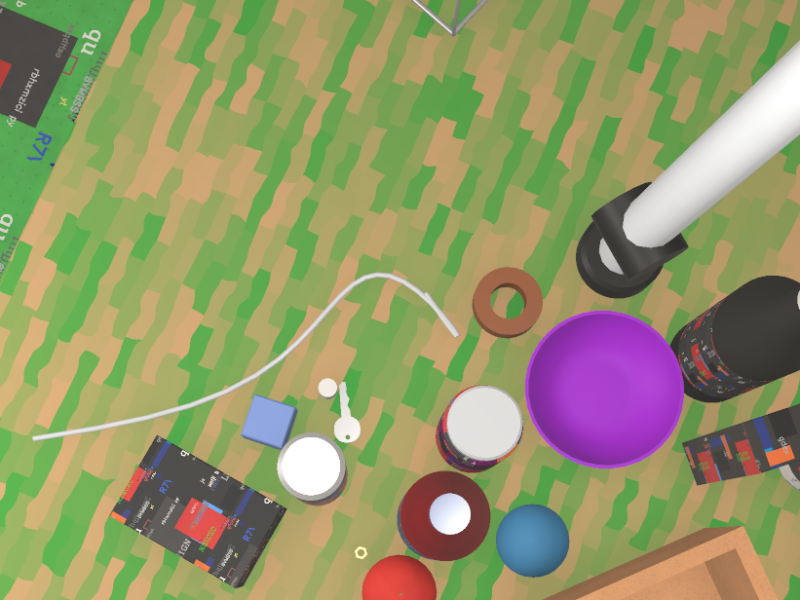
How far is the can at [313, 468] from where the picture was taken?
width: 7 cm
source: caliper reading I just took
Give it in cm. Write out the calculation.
True size = 7.0 cm (from the question)
Edge pixels: (287, 442), (340, 495)
Size in the image = sqrt((340 - 287)^2 + (495 - 442)^2) = 75 px
Focal length: about 1320 px
Depth = focal length * true size / size in the image = 1320 * 7.0 / 75 = 123.2 cm
